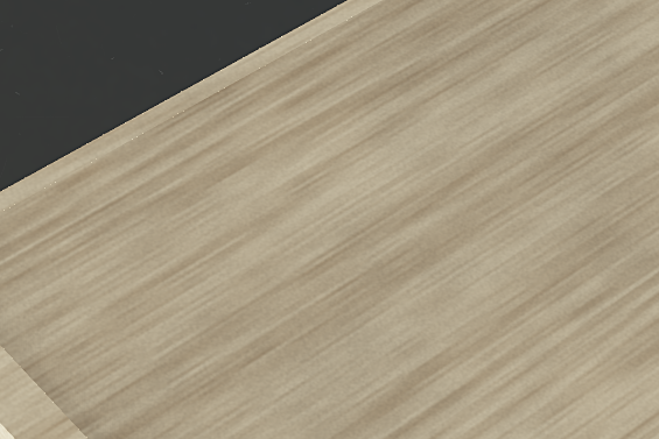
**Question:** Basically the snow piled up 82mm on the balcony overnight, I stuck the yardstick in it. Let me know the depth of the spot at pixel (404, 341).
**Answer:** 522mm.

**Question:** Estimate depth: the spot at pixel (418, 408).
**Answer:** 513mm.

